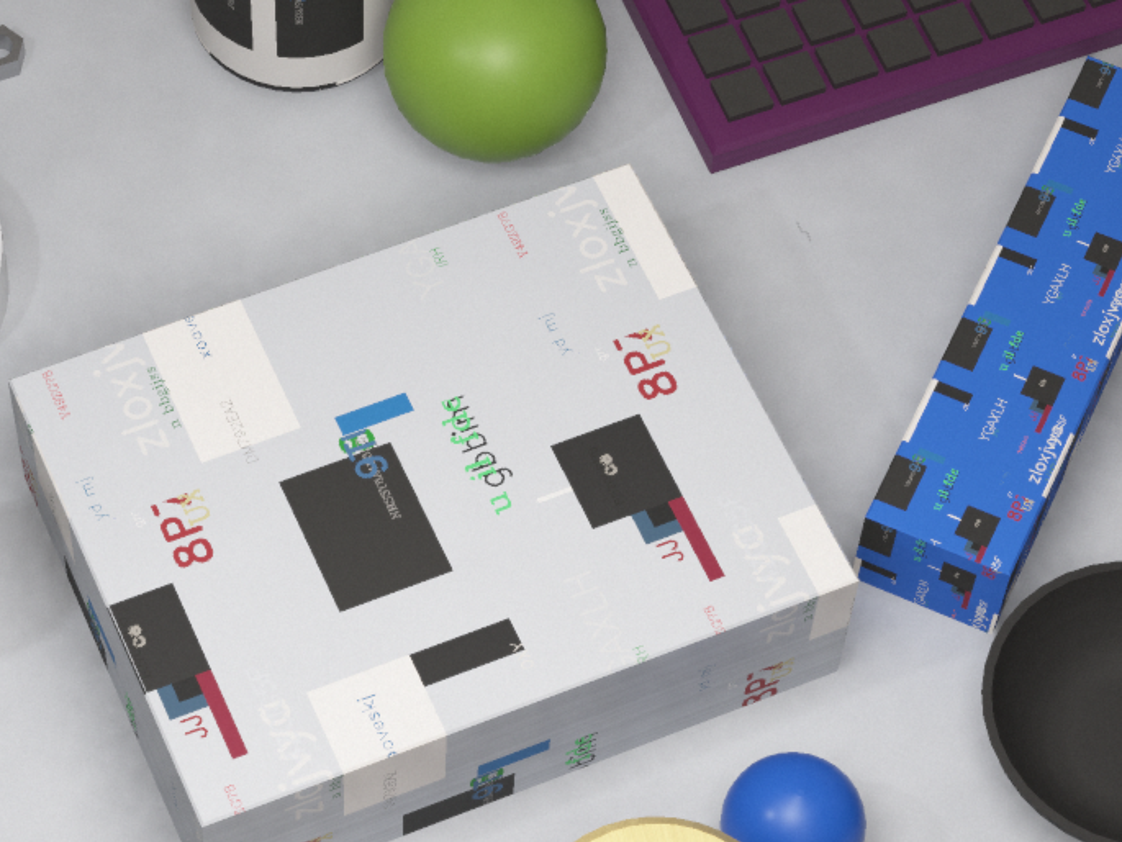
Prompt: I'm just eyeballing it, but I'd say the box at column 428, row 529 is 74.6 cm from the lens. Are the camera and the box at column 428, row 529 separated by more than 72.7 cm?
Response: Yes

